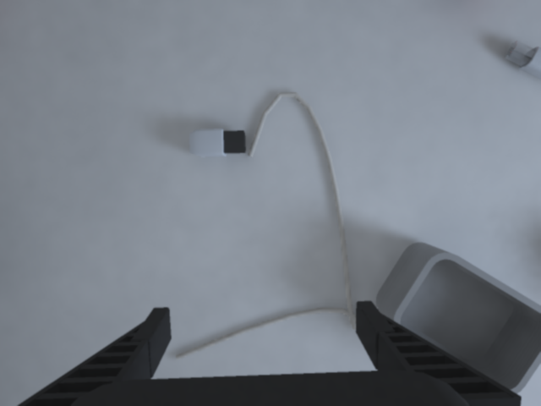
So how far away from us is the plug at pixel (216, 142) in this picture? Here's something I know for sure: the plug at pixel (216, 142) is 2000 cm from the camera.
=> Roughly 25.6 cm. The 2000 cm figure must have the wrong number or unit.
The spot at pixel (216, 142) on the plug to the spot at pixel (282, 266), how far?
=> roughly 11.4 cm
